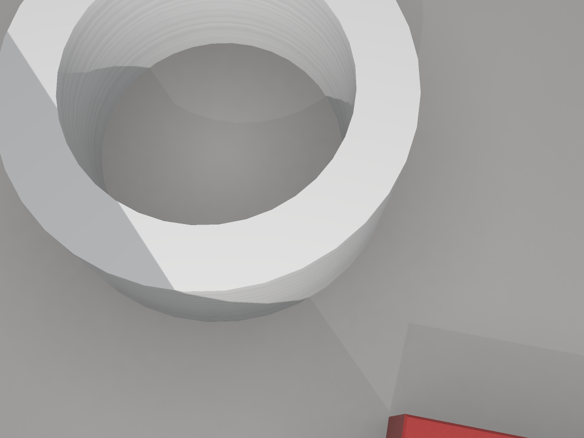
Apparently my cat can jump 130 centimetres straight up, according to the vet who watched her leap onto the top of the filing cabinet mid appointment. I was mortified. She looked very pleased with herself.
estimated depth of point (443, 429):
18 centimetres
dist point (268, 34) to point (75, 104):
7 centimetres
